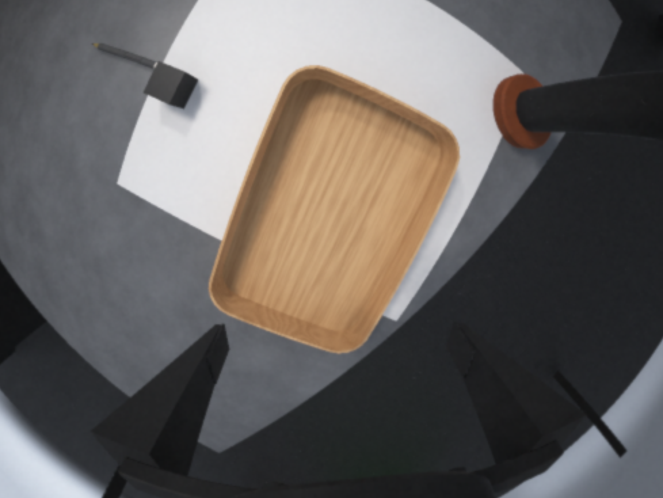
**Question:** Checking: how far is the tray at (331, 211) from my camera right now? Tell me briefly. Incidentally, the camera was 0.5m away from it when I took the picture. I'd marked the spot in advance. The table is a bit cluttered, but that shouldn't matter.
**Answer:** 0.5m, as you mentioned.

